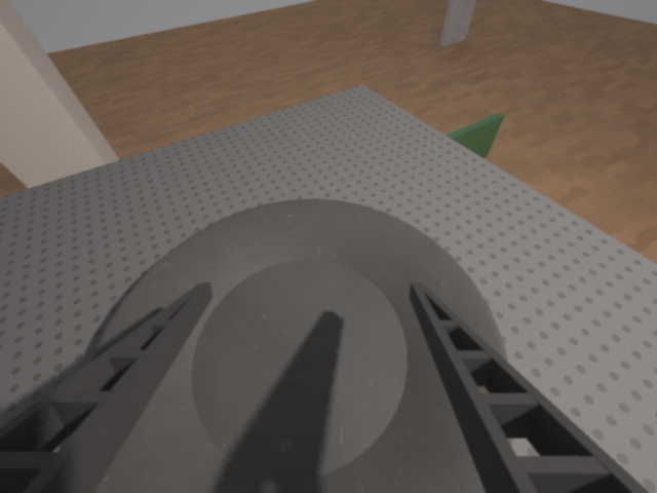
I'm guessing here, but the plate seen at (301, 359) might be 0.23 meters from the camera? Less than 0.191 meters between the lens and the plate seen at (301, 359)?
Yes.
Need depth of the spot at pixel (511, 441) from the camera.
0.112 meters.
